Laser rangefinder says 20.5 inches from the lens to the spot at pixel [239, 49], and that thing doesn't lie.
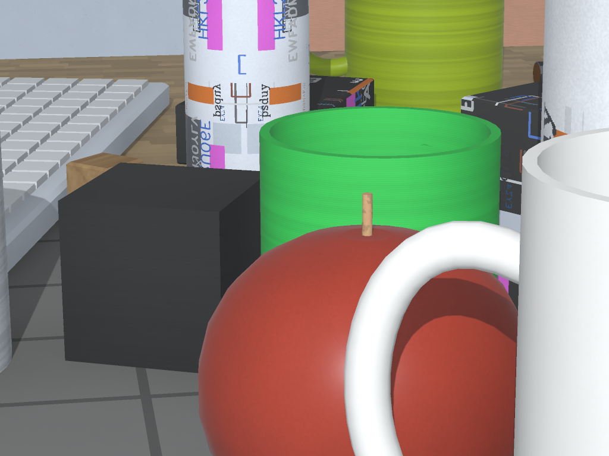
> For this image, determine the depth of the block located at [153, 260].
15.6 inches.
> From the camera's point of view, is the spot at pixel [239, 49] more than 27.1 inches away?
No.
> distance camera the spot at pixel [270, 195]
14.7 inches.
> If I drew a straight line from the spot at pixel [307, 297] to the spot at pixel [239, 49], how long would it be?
9.4 inches.
